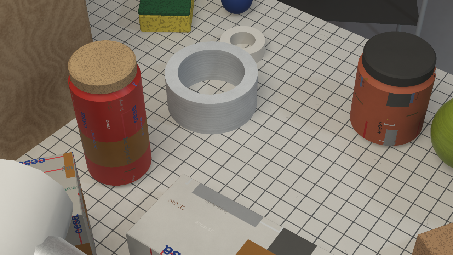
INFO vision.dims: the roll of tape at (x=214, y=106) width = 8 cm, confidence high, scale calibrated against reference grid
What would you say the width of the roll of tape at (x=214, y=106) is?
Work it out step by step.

True size = 8.0 cm (given)
No estimate is needed, so the answer is 8.0 cm.
